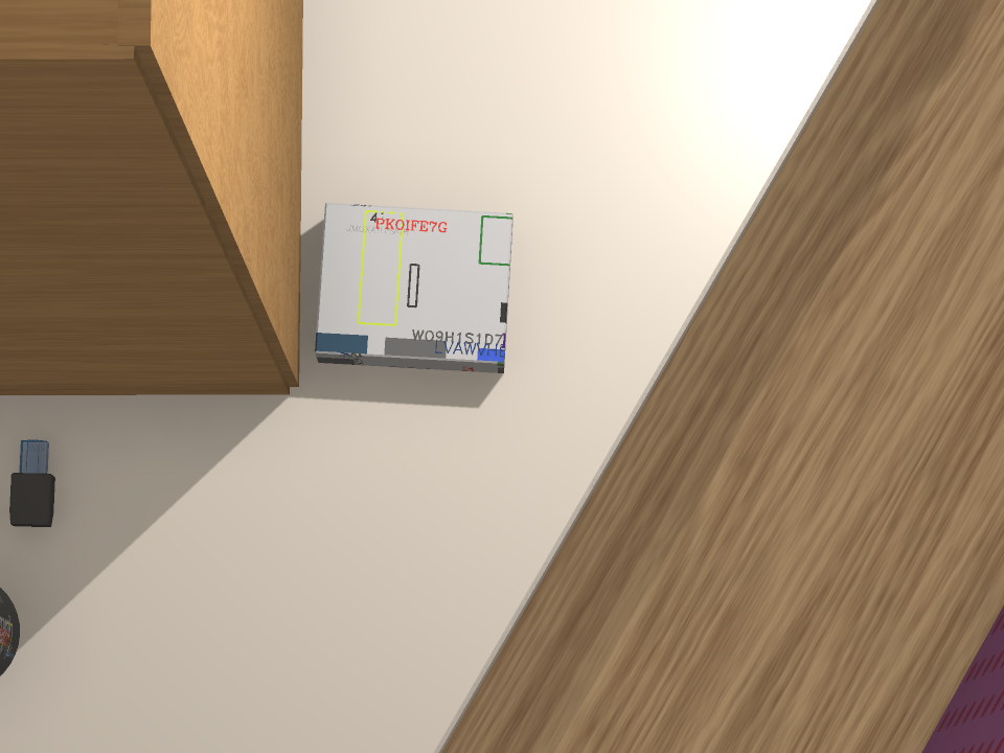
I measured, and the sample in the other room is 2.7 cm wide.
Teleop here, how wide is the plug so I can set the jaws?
Around 2 cm.
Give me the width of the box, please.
Around 8 cm.
